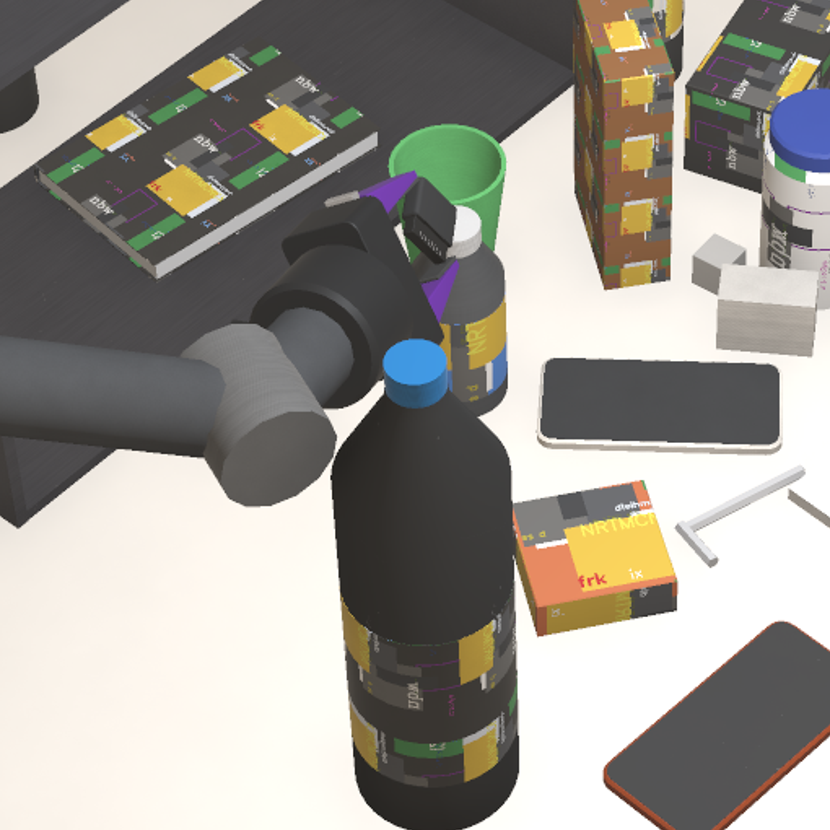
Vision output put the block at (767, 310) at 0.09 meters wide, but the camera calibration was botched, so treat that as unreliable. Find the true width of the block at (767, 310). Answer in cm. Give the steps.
Distance ≈ 200.1 cm
Endpoints: (719, 306), (816, 314)
Apparent size = √((816 - 719)² + (314 - 306)²) = 97 px
Focal length ≈ 3380 px
Physical size = distance × apparent size / focal length = 200.1 × 97 / 3380 = 5.7 cm
